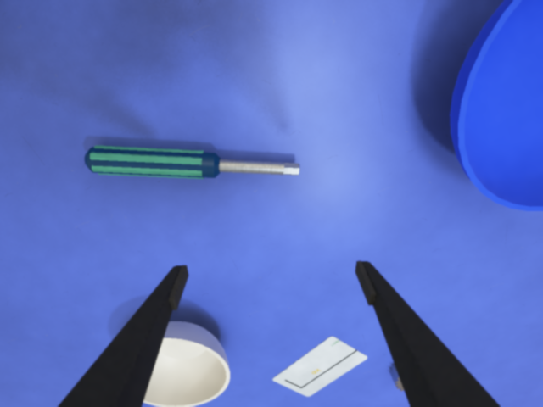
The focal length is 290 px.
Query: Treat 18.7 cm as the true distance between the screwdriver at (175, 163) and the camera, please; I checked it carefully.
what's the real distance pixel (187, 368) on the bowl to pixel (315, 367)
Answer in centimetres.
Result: 14
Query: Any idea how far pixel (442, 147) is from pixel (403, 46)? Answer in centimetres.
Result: 7.9
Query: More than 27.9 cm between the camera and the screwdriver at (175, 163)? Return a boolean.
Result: false
